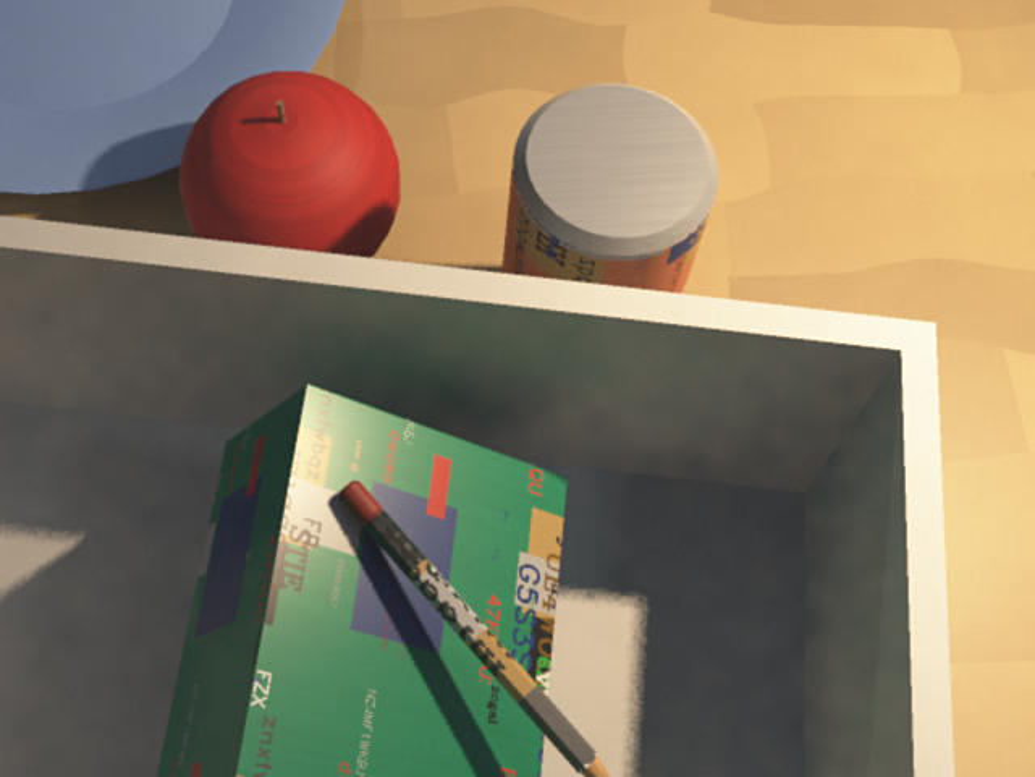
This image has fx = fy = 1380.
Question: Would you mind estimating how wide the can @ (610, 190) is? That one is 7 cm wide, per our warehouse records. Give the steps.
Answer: Real size ≈ 7.0 cm (from the question)
There's nothing to calculate: the width is 7.0 cm.
